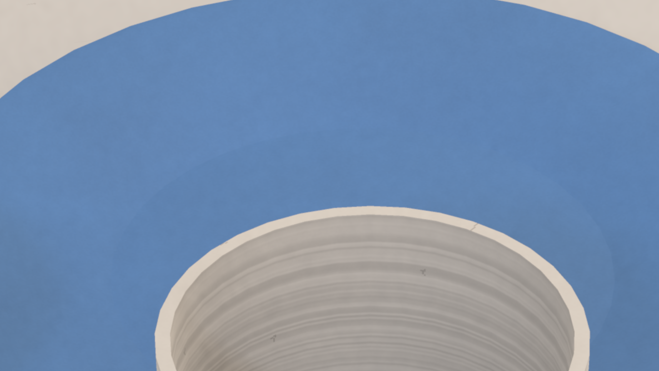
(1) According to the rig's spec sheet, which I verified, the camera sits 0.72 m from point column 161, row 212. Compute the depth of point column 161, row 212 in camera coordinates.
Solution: The range from the camera to point column 161, row 212 is 0.72 m.
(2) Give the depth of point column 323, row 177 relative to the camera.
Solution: Point column 323, row 177 has a depth from the camera of 0.73 m.
